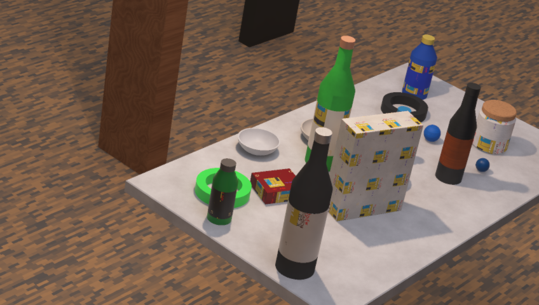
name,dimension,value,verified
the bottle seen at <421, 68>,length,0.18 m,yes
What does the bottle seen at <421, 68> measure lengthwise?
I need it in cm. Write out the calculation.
True size ≈ 18.0 cm (from the question)
No estimate is needed, so the answer is 18.0 cm.
